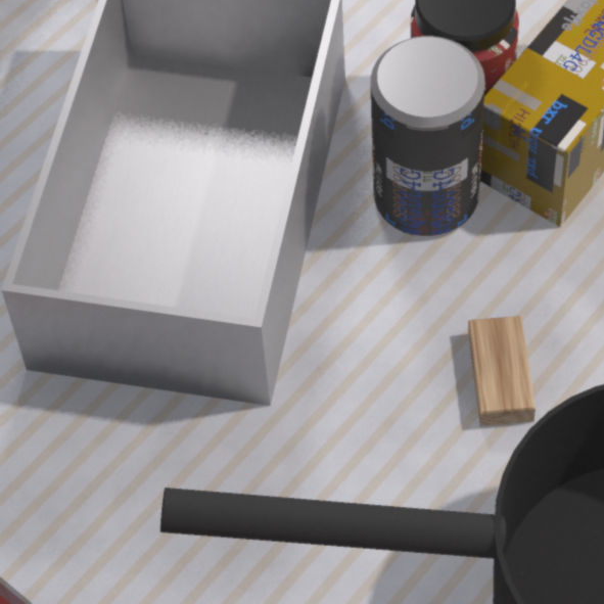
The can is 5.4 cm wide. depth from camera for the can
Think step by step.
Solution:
True size ≈ 5.4 cm (as stated)
Opposite edges: (372, 136), (481, 136)
Size in pixels = 481 - 372 = 109 px
Focal length ≈ 1970 px
Distance = focal length × true size / size in pixels = 1970 × 5.4 / 109 = 97.6 cm
